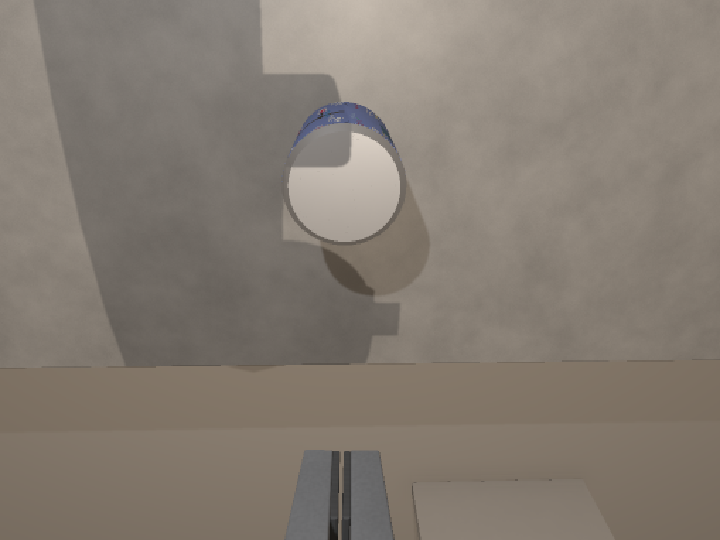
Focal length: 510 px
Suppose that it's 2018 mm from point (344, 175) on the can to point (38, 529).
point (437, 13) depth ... 383 mm
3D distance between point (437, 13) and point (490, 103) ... 78 mm
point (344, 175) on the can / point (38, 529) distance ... 2018 mm
